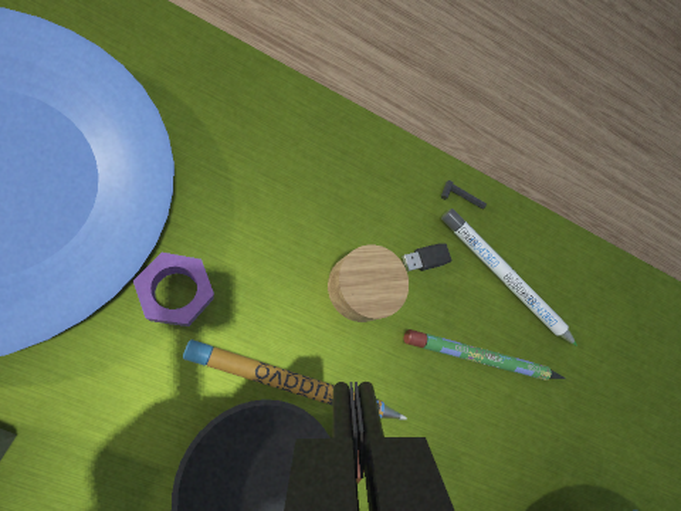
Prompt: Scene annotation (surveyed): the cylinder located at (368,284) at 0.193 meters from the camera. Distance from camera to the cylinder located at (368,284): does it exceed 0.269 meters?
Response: no

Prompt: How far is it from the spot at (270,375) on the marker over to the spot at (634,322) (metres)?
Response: about 0.242 meters

